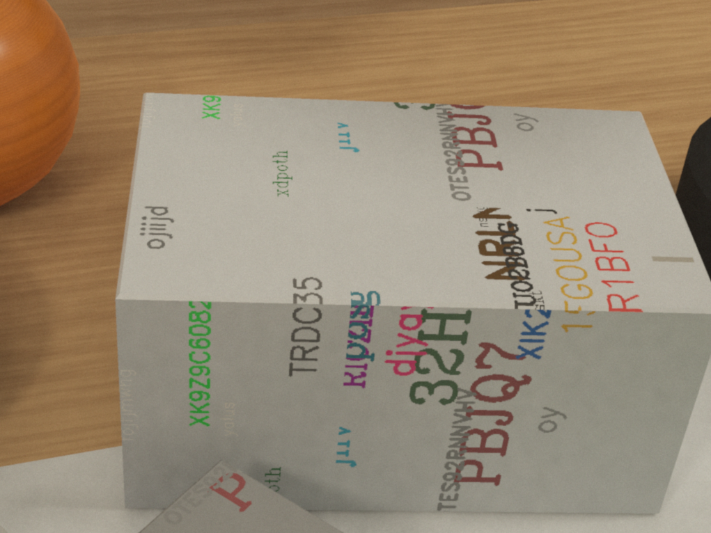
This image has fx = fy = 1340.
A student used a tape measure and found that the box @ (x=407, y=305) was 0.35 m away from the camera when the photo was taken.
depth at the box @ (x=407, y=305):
0.35 m.
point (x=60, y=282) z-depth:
0.48 m.
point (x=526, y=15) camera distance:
0.66 m.
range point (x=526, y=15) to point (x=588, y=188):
0.28 m.
